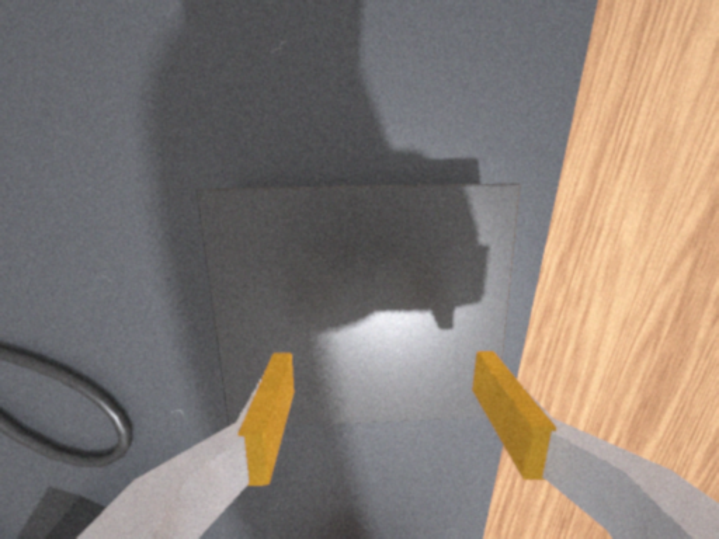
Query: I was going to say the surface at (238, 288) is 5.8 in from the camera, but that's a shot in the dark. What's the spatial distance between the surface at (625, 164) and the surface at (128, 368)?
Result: 10.4 in.
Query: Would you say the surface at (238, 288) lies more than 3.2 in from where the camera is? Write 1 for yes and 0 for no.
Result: 1
